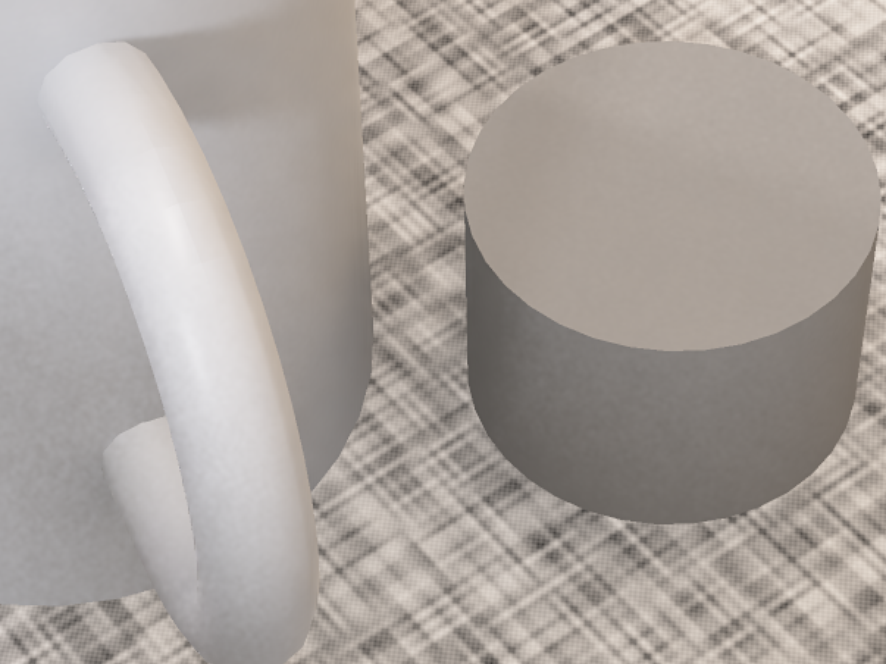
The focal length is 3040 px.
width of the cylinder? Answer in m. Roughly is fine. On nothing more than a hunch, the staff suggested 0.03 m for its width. 0.04
